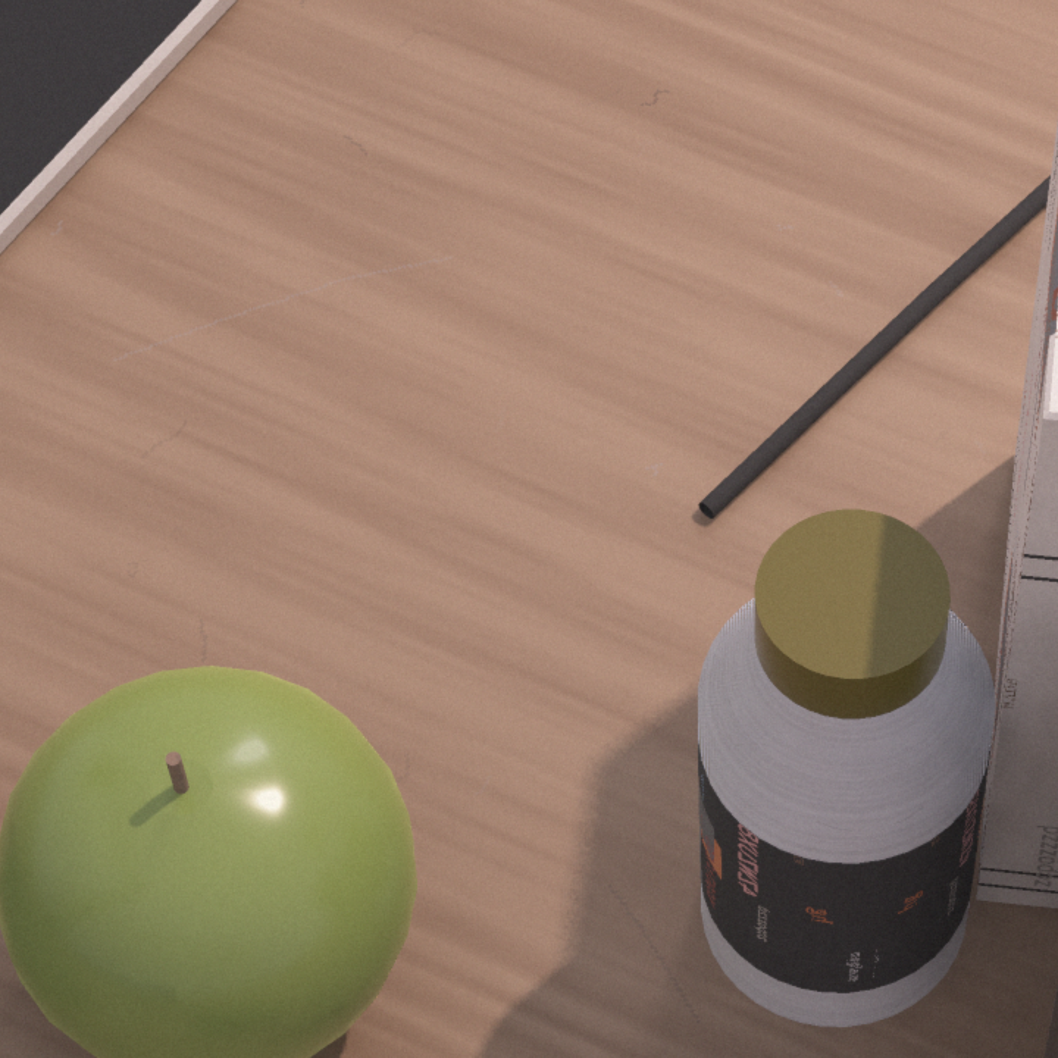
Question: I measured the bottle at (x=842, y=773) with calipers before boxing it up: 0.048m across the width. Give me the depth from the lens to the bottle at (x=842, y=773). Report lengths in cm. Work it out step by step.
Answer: Physical span = 4.8 cm (as stated)
Edges: (698, 768), (988, 768)
Apparent span = 988 − 698 = 290 px
Focal length ≈ 3570 px
Distance = focal length × physical span / apparent span = 3570 × 4.8 / 290 = 59.1 cm
